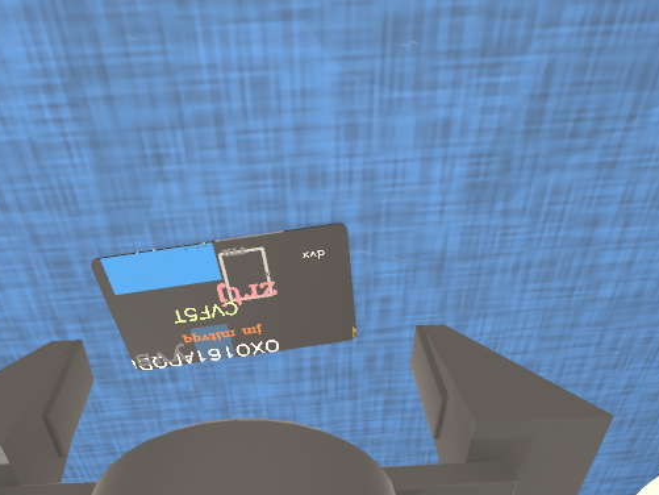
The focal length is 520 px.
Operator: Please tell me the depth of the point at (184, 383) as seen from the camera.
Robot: about 20.8 centimetres
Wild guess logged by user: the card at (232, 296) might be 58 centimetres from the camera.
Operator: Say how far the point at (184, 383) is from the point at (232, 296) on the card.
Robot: about 5 centimetres
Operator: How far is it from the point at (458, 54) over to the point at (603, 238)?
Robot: about 9 centimetres
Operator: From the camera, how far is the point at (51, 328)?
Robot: about 18.4 centimetres
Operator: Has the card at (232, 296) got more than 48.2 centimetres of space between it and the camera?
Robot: no
